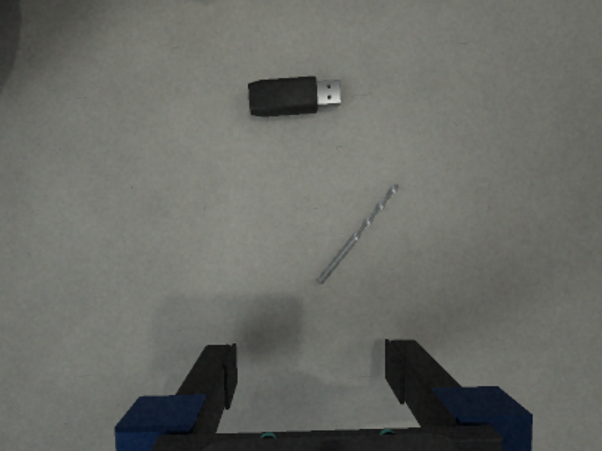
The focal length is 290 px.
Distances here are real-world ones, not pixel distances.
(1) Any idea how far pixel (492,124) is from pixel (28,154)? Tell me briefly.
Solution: roughly 250 mm
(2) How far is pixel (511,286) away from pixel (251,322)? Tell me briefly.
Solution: approx 142 mm
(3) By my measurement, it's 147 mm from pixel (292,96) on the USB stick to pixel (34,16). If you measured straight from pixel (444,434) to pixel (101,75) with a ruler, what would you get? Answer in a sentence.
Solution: I get 218 mm.
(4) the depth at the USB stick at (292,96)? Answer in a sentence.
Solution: The depth is 150 mm.
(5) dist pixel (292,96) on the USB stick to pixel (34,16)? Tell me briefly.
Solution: From what you told me, 147 mm.
